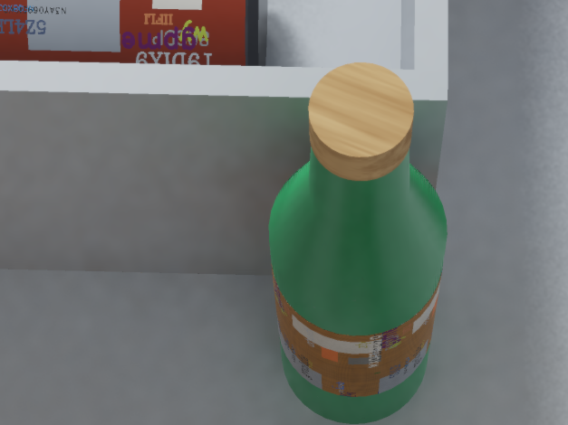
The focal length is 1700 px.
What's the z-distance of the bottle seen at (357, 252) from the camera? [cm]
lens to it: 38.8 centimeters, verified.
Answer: 38.8 centimeters.
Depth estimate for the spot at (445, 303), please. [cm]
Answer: 51.1 centimeters.
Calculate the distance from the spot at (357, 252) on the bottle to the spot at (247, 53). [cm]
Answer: 12.3 centimeters.
